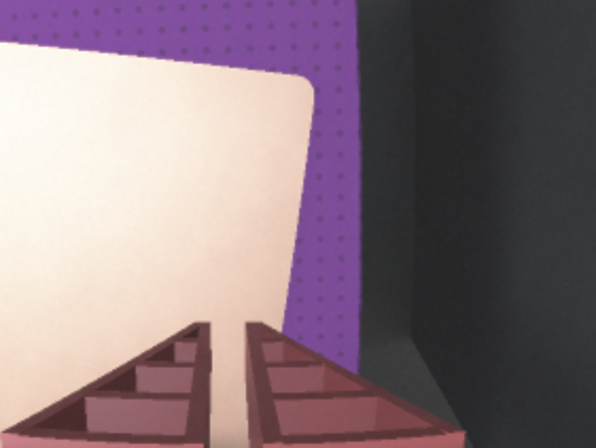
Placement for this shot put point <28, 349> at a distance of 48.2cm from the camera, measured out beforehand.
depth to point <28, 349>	48.2cm.
